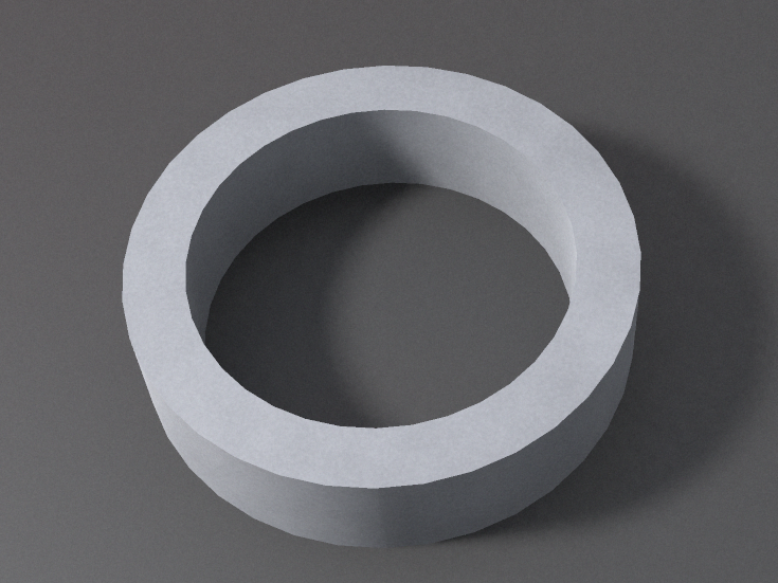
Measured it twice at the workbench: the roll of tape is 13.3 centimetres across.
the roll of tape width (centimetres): 13.3
